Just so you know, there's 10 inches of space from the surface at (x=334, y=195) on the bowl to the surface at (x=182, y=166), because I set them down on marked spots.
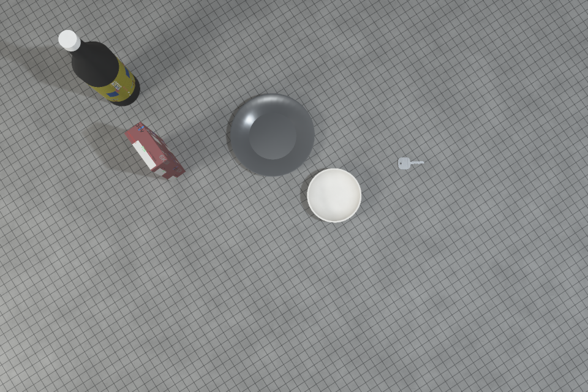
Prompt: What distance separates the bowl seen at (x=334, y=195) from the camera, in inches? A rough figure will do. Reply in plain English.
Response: Depth: 37 inches.

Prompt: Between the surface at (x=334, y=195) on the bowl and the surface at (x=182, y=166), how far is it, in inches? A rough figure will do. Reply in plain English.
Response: It comes to 10 inches.

